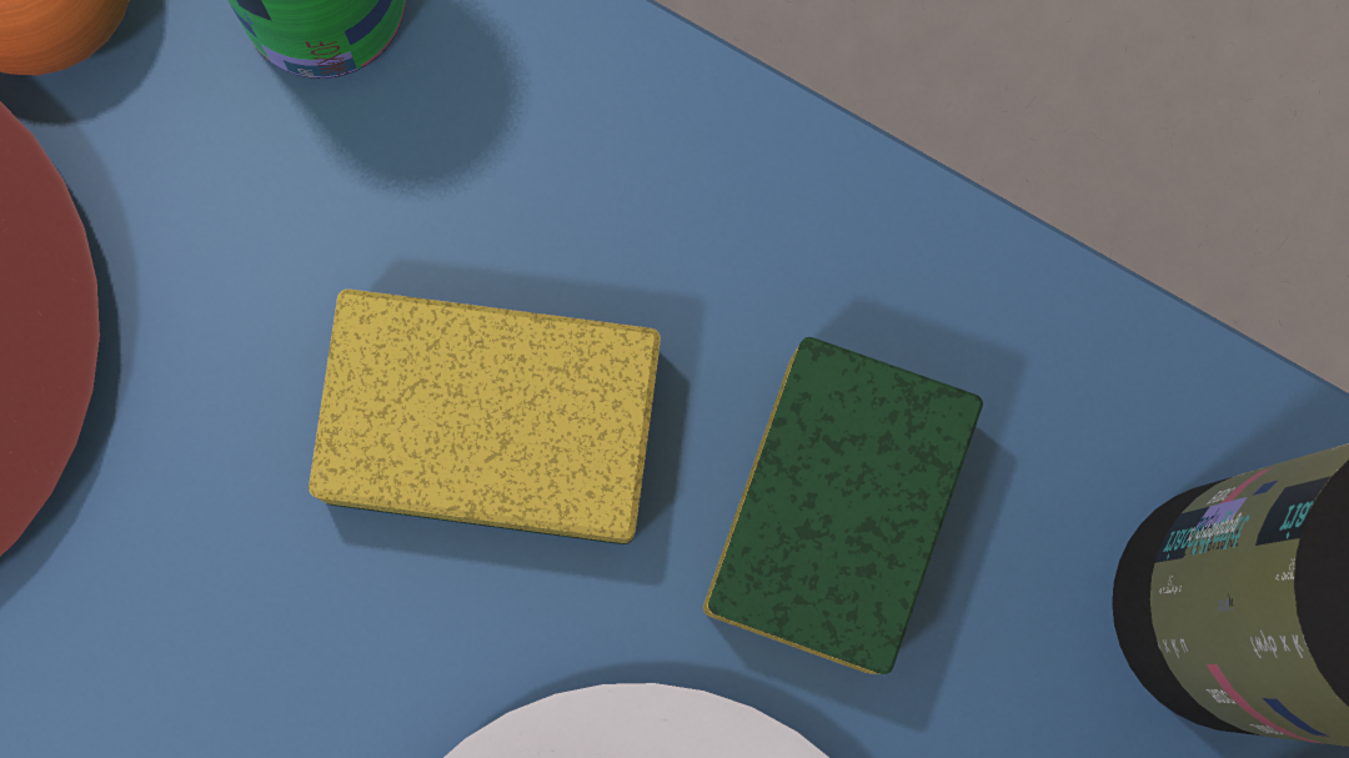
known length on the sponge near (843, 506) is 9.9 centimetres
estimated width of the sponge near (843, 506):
6.5 centimetres
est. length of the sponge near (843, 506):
9.9 centimetres
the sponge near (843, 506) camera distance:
61.7 centimetres
